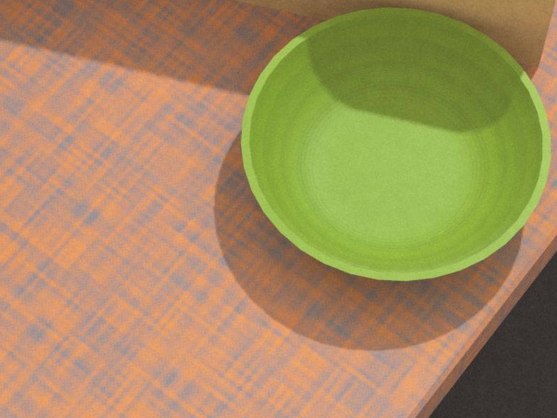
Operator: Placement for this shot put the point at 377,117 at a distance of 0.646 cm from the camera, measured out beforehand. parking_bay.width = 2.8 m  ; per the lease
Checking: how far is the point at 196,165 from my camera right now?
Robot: 0.642 m.
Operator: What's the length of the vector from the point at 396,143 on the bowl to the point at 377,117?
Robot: 0.013 m.
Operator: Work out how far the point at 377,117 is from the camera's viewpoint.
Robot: 0.646 cm can't be right. It looks like about 0.646 m.
